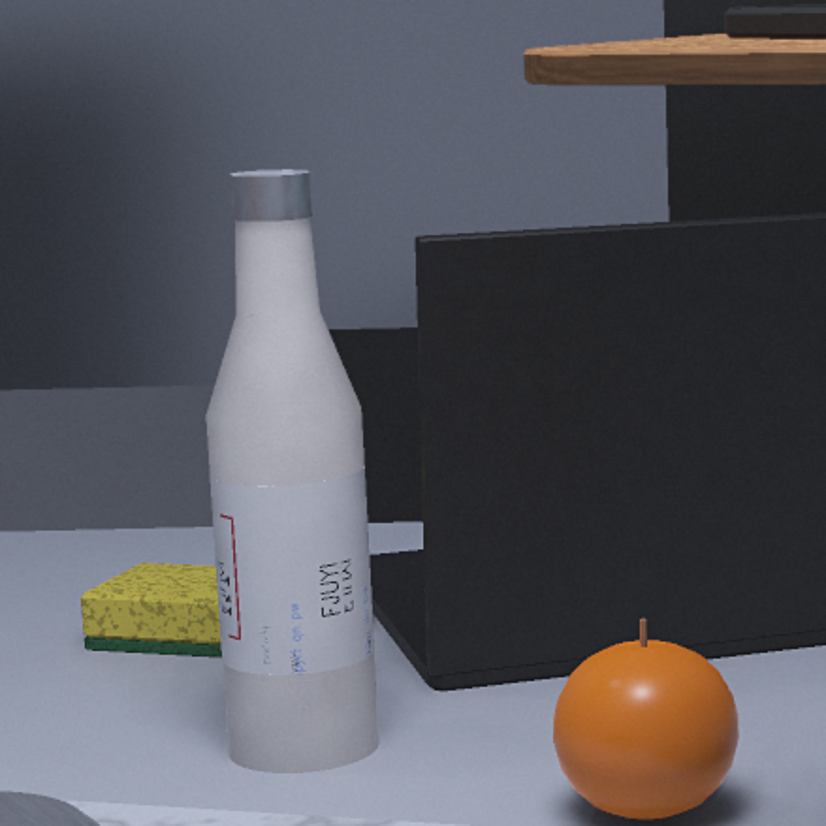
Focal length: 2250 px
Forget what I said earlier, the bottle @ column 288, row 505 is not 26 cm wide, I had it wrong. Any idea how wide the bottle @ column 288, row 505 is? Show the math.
Distance ≈ 86.8 cm
Endpoints: (209, 475), (363, 466)
Span in pixels = √((363 − 209)² + (475 − 466)²) = 154 px
Physical span = distance × span in pixels ÷ focal length = 86.8 × 154 ÷ 2250 = 5.9 cm
